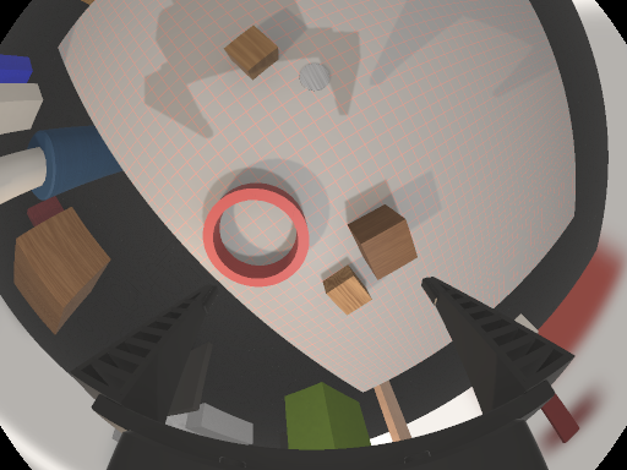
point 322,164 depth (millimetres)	198
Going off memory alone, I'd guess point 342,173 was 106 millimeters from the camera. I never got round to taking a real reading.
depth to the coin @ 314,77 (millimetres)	163
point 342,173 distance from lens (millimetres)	203
